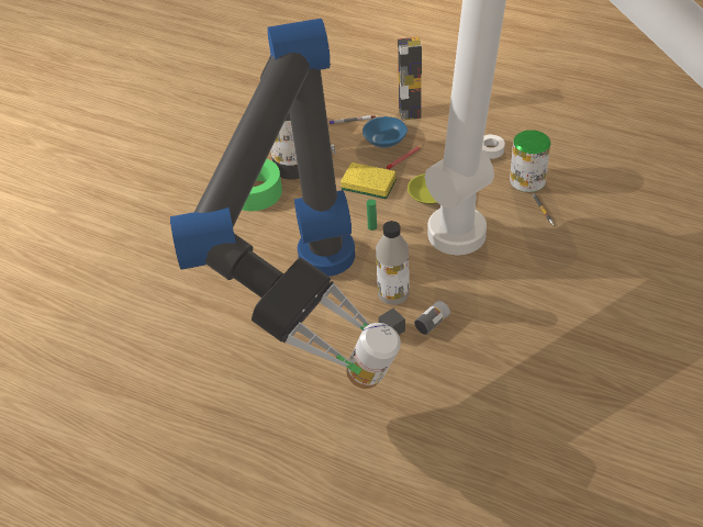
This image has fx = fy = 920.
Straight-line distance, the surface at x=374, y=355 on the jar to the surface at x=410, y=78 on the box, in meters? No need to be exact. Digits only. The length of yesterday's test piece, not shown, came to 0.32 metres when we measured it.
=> 0.9
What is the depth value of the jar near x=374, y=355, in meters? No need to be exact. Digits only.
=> 1.3
